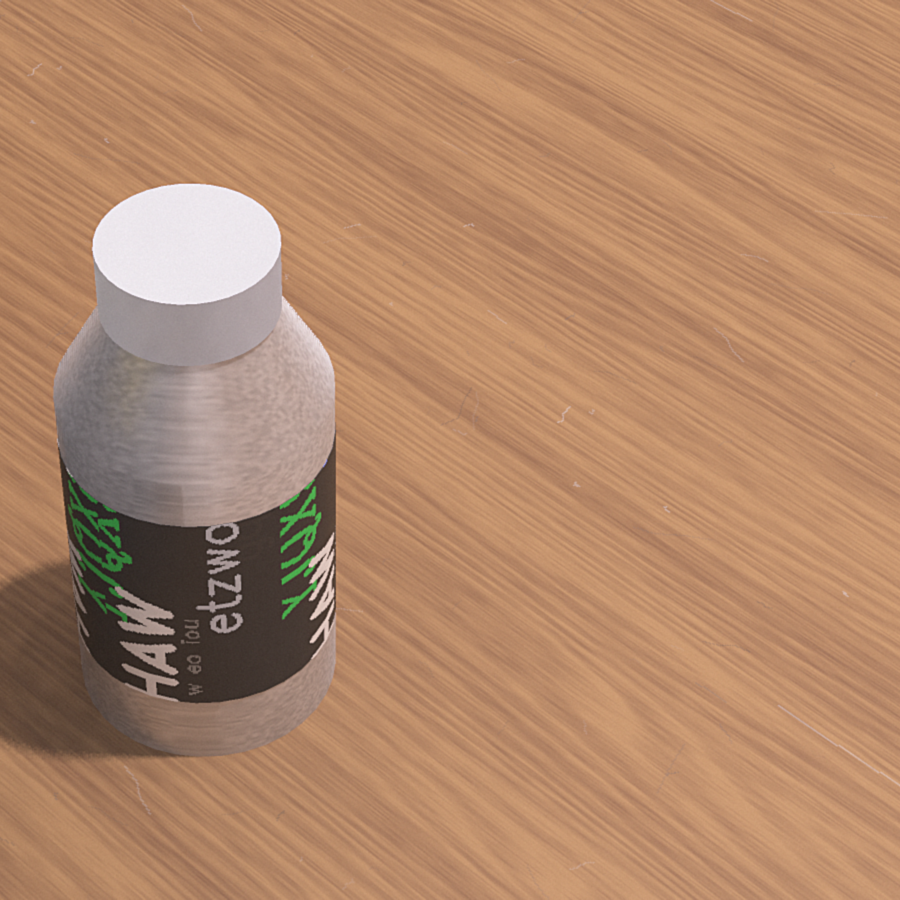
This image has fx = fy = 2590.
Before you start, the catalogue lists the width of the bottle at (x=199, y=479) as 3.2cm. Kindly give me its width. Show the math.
Real span ~ 3.2 cm, as given
So the width is 3.2 cm.
